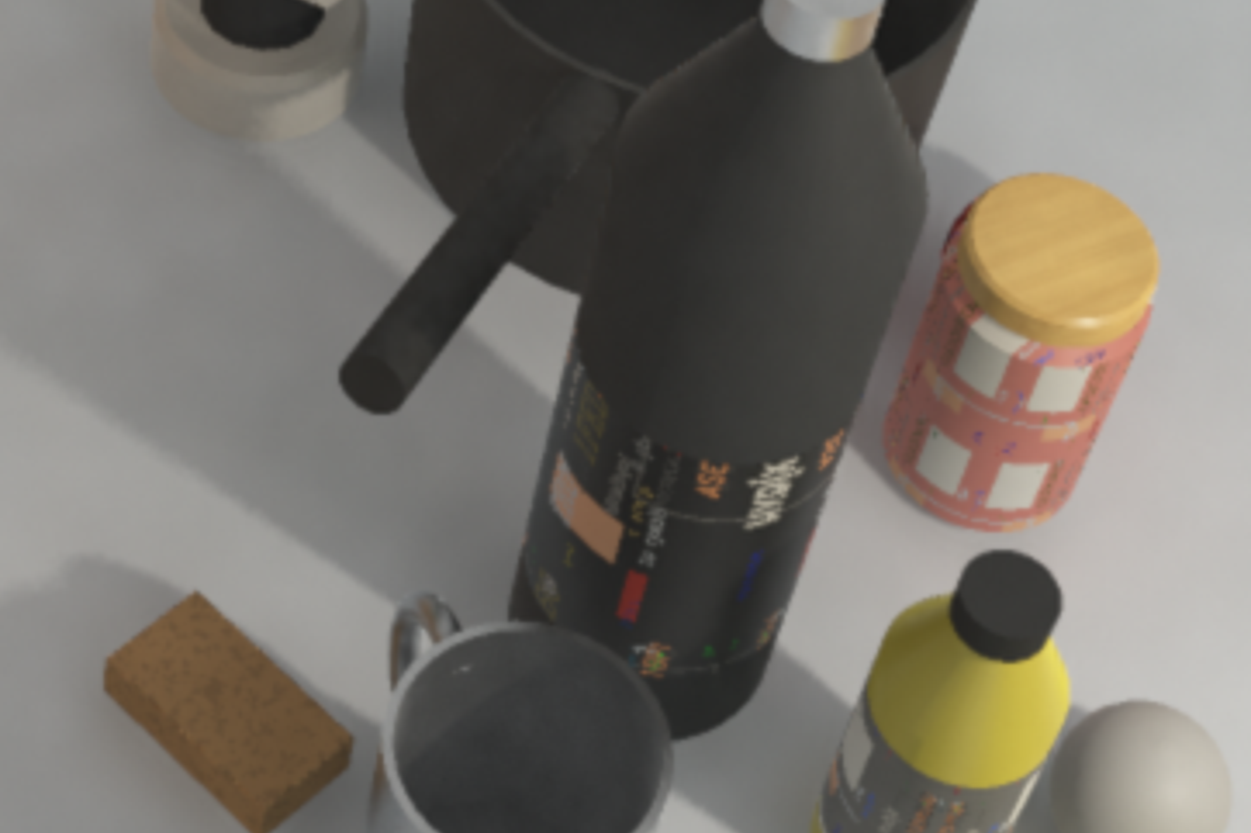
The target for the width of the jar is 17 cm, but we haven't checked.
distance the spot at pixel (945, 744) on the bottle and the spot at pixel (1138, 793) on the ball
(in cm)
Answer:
About 9 cm apart.
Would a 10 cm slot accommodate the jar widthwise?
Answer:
Yes.
